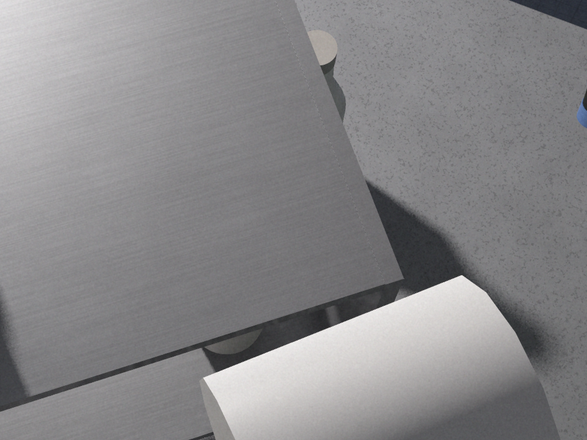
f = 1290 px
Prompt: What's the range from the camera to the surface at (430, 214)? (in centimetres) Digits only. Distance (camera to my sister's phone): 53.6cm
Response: 117

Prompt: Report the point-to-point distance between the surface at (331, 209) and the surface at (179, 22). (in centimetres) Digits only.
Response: 13.6

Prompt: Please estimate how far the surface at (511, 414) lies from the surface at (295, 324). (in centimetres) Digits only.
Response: 46.9

